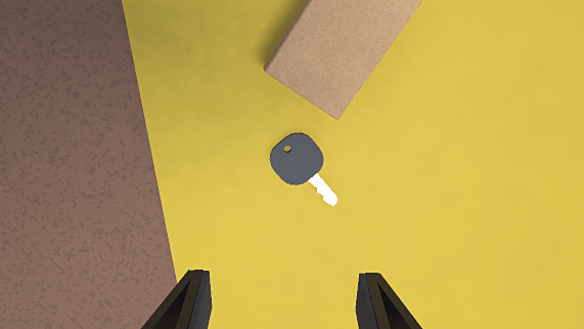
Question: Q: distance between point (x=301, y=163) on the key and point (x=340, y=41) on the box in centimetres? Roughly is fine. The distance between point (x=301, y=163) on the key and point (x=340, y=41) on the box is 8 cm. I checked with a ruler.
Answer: 8 cm.

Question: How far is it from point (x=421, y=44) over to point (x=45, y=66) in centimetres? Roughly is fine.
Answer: 22 cm.

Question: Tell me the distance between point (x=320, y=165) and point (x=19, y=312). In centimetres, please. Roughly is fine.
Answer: 23 cm.

